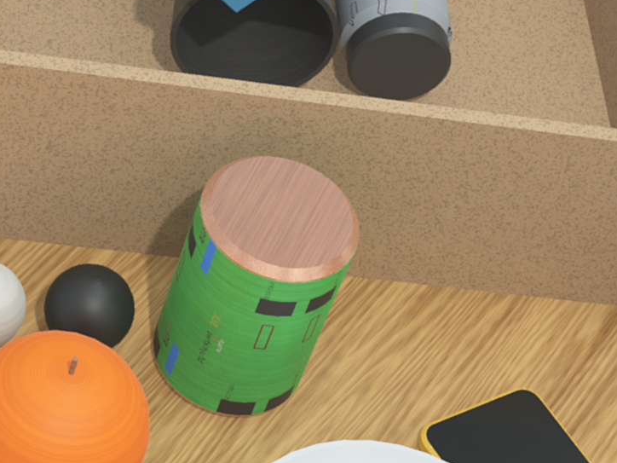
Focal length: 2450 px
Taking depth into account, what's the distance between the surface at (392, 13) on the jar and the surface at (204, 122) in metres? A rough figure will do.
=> 0.18 m
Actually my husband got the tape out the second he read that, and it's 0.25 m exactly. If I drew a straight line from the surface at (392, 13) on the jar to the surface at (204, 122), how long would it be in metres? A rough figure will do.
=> 0.25 m
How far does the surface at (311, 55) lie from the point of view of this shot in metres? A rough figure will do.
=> 1.77 m
